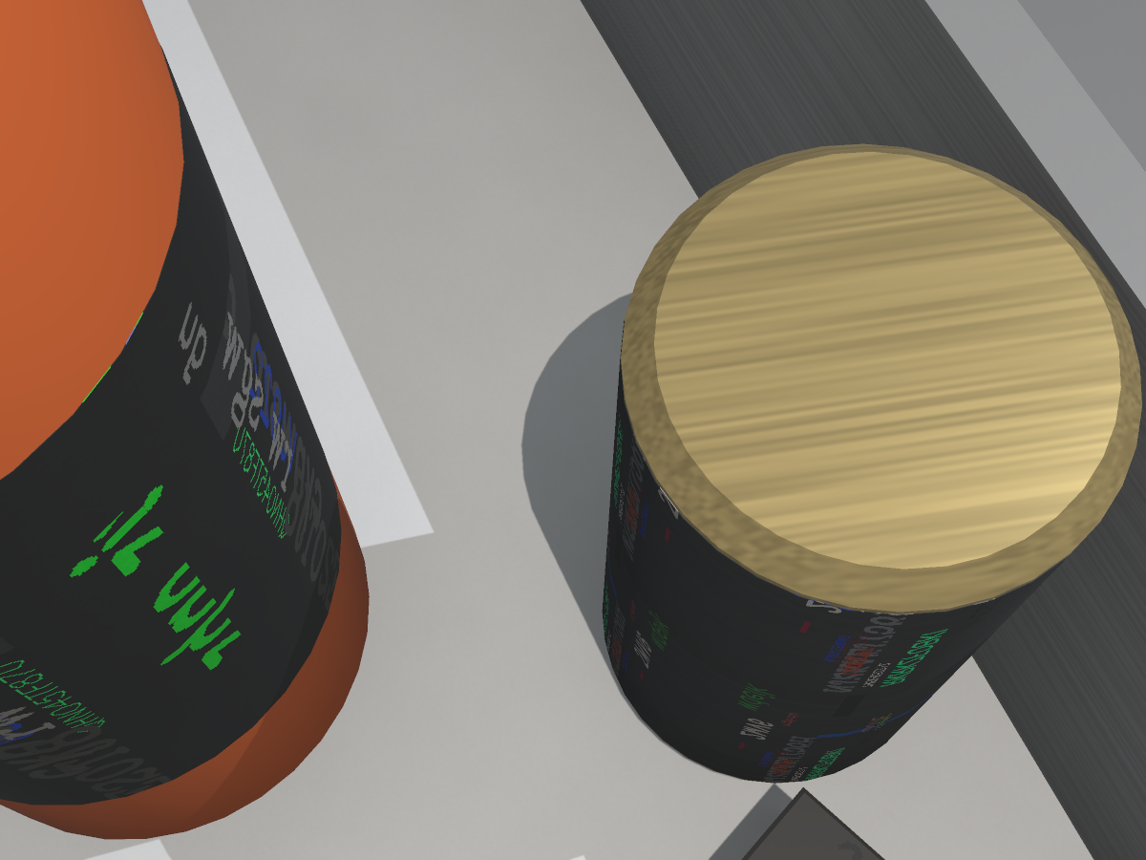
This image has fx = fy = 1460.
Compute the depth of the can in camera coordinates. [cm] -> 17.7 cm.
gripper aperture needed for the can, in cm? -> 6.5 cm.
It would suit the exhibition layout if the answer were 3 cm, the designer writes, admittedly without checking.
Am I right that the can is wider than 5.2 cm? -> Yes.
